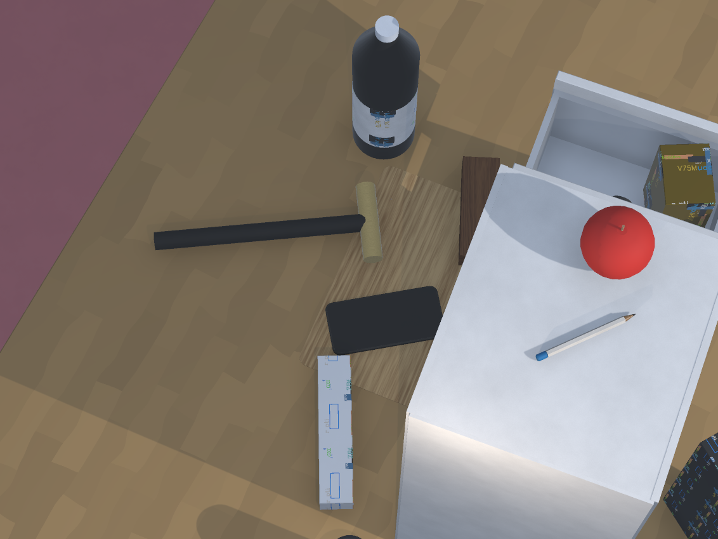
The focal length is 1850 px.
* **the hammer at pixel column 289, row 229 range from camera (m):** 2.53
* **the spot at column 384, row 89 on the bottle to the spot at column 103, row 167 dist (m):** 1.18
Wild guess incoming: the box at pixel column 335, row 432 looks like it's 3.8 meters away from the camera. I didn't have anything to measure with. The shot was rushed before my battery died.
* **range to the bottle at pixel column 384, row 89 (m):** 2.39
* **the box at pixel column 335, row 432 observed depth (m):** 2.42
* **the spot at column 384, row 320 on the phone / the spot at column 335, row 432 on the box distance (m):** 0.18
